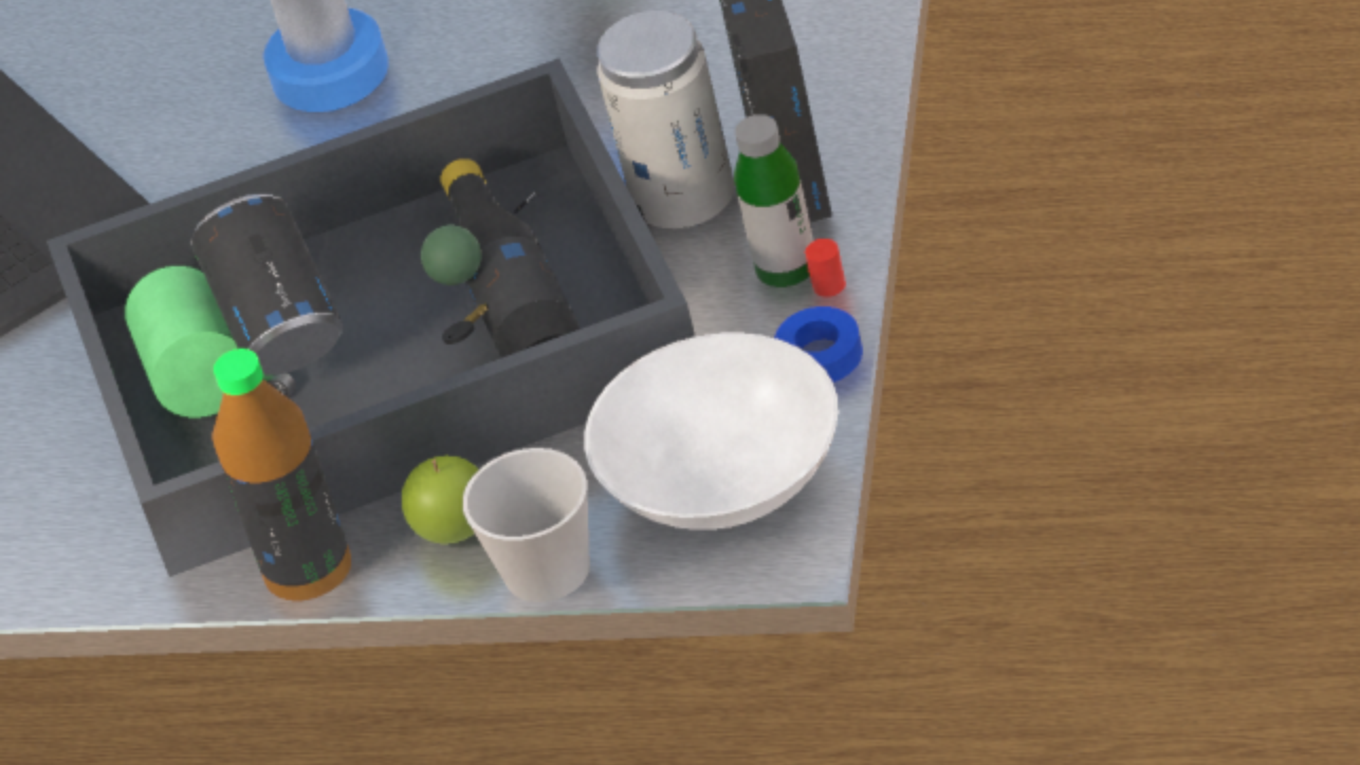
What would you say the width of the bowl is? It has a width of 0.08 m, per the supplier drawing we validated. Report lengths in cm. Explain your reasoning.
Physical span ~ 8.0 cm (as stated)
So the width is 8.0 cm.
